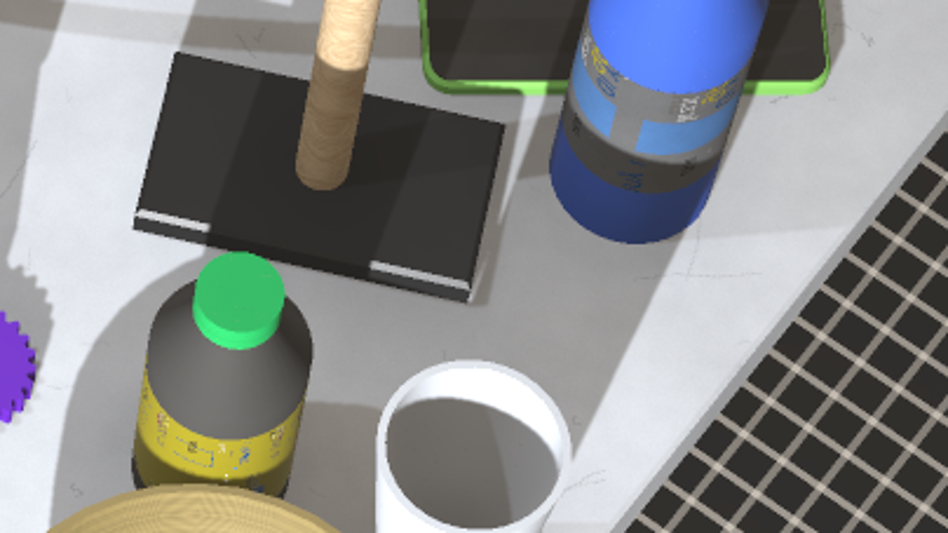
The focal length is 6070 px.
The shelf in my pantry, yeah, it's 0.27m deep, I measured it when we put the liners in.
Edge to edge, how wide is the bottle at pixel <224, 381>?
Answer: 0.05m, roughly.
